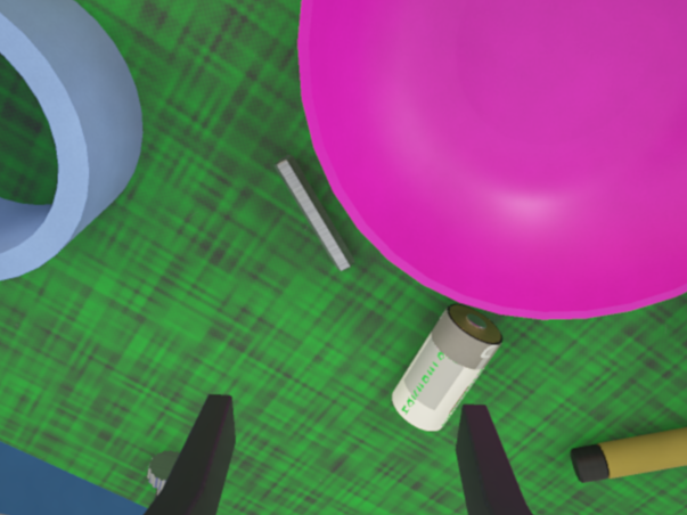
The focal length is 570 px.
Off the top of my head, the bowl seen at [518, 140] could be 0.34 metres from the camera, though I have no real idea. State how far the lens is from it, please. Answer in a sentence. The camera sees the bowl seen at [518, 140] at a depth of 0.208 metres.
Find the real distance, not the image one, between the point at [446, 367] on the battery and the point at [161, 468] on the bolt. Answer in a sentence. The Euclidean distance from the point at [446, 367] on the battery to the point at [161, 468] on the bolt measures 0.148 metres.
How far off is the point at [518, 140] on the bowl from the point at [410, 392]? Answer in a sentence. In the real scene, the point at [518, 140] on the bowl and the point at [410, 392] are separated by 0.11 metres, point to point.
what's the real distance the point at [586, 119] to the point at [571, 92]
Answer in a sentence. The point at [586, 119] and the point at [571, 92] are 0.011 metres apart.
